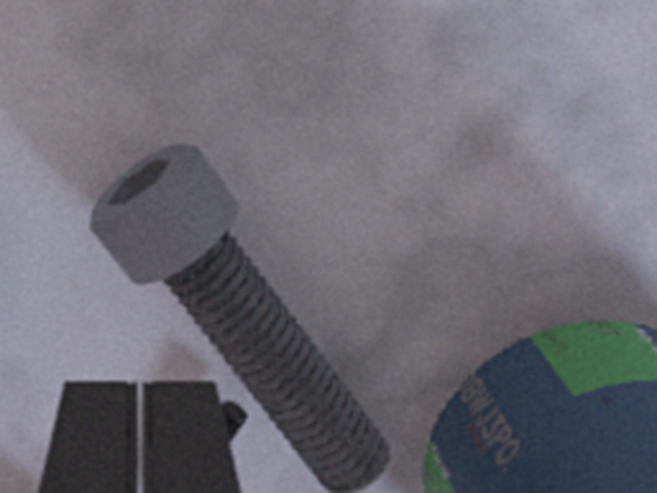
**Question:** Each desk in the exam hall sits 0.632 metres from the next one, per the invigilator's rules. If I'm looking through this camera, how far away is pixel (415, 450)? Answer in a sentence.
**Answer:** The camera is separated from pixel (415, 450) by 0.251 metres.

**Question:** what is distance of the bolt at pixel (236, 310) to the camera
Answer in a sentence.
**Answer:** The bolt at pixel (236, 310) has a depth from the camera of 0.209 metres.

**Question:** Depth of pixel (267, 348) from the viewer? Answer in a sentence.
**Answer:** The camera sees pixel (267, 348) at a depth of 0.213 metres.

